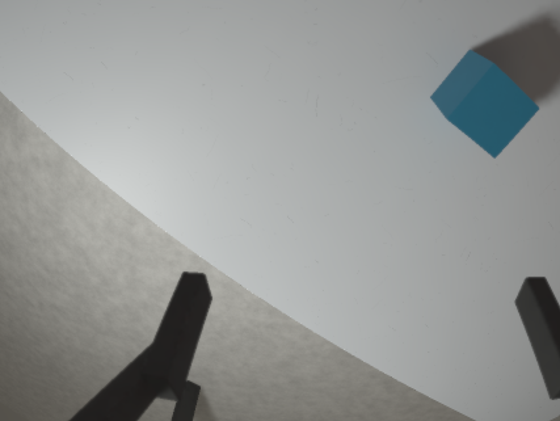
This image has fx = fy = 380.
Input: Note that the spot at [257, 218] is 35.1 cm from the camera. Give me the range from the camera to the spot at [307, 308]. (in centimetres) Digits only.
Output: 41.3
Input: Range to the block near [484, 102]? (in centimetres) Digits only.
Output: 21.4
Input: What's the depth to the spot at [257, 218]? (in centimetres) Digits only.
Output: 35.1
